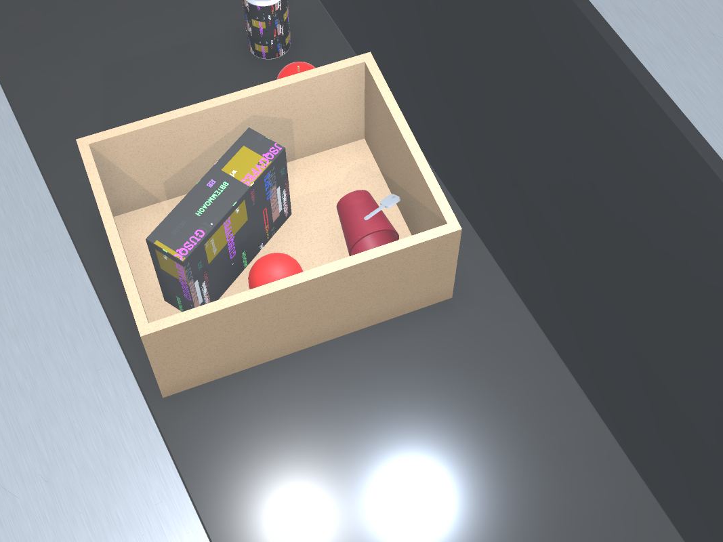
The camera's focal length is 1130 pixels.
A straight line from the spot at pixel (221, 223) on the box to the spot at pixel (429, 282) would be 0.27 m long.
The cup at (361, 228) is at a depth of 1.48 m.
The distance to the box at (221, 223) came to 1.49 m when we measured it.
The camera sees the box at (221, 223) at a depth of 1.49 m.
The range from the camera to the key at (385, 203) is 1.6 m.
